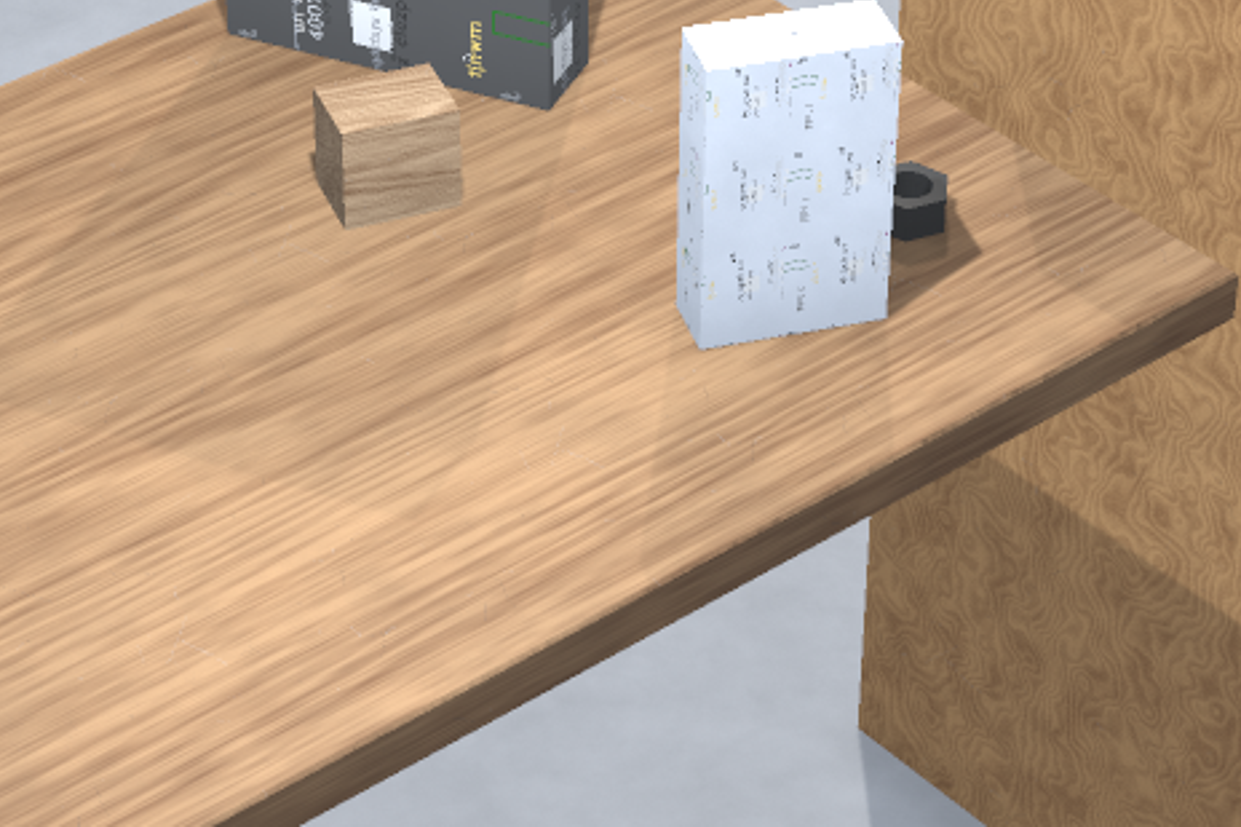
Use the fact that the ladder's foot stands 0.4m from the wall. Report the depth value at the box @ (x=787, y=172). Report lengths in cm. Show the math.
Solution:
Real size ≈ 10.2 cm
Edges: (681, 173), (892, 177)
Apparent size = √((892 - 681)² + (177 - 173)²) = 211 px
Focal length ≈ 3890 px
Distance = focal length × real size / apparent size = 3890 × 10.2 / 211 = 188.0 cm
